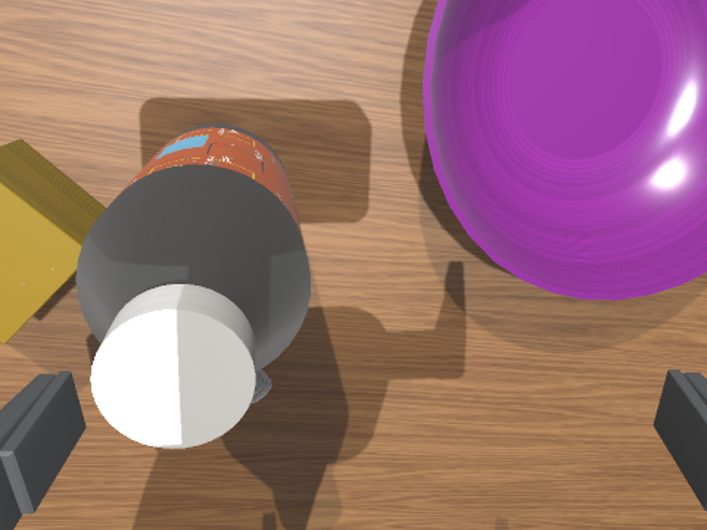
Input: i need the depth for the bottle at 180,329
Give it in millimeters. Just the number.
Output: 114
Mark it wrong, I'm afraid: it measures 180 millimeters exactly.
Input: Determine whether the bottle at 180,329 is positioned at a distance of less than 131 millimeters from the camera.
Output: No.
